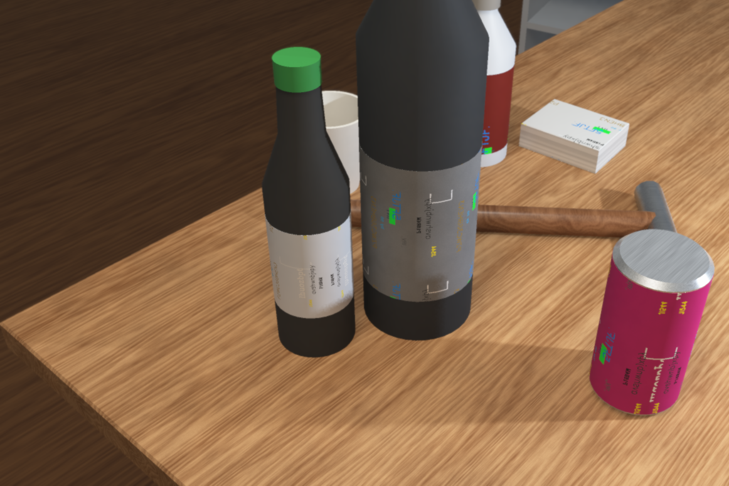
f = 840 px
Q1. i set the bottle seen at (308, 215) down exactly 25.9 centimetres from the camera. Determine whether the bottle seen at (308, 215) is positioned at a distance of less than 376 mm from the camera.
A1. yes

